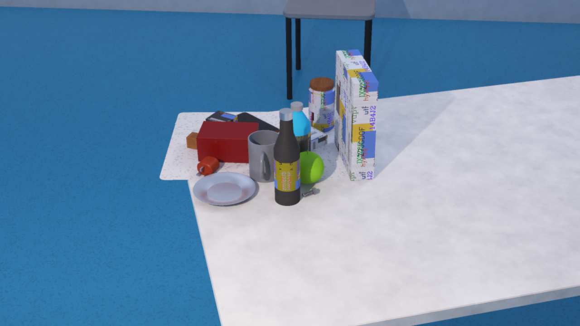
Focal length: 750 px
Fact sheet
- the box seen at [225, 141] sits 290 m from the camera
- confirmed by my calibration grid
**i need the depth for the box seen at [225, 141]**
I think there's been a mix-up: it looks like 1.89 m, not 290 m.

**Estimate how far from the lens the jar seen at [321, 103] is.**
Roughly 2.01 m.

